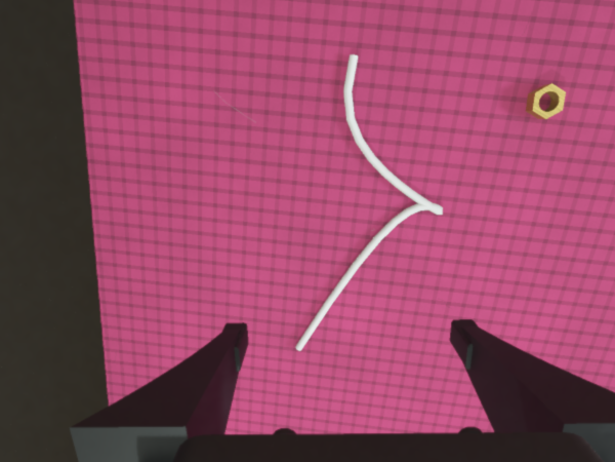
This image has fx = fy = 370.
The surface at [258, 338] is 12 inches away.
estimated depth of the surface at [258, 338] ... 12 inches
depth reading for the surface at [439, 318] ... 11 inches
